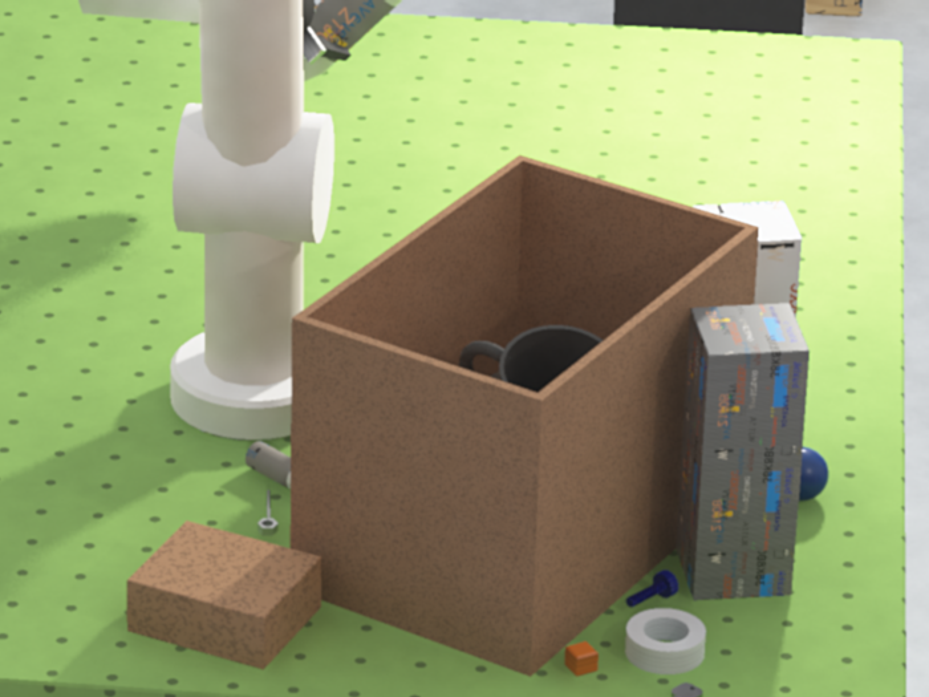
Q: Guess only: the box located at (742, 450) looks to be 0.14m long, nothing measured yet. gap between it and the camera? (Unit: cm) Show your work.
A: Real size ≈ 21.1 cm
Endpoints: (734, 597), (751, 306)
Apparent size = sqrt((751 - 734)^2 + (597 - 306)^2) = 291 px
Focal length ≈ 4440 px
Depth = focal length * real size / apparent size = 4440 * 21.1 / 291 = 321.9 cm
